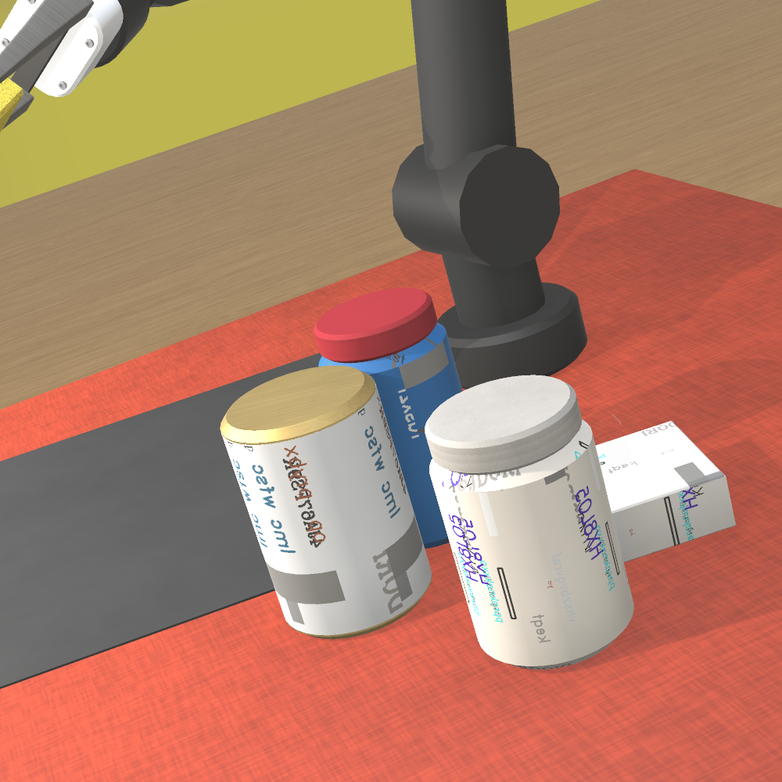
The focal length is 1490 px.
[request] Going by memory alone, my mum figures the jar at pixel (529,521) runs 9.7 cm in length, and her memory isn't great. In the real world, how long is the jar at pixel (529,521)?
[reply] roughly 12.2 cm
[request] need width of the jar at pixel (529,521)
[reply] roughly 6.7 cm
